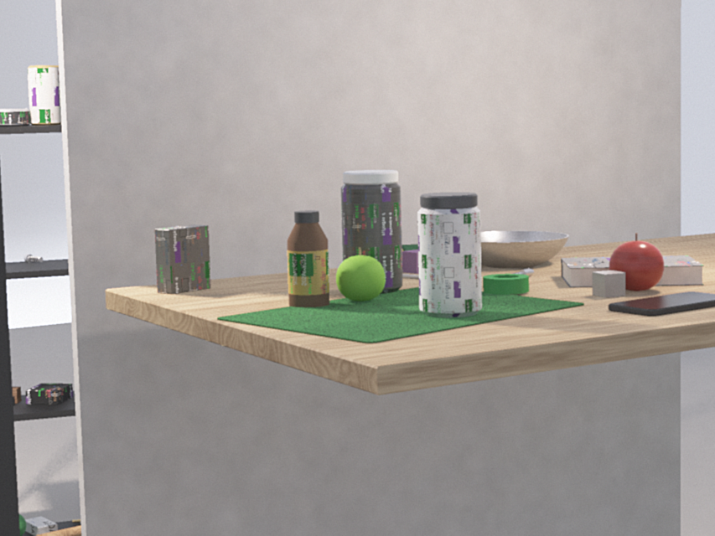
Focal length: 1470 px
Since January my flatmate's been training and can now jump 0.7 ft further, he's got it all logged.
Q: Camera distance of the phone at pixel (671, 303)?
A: approximately 5.5 ft
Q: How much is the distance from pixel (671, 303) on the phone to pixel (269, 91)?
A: approximately 2.5 ft
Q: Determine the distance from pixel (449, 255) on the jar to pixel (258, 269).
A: approximately 2.1 ft
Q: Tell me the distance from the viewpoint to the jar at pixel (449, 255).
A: approximately 5.3 ft
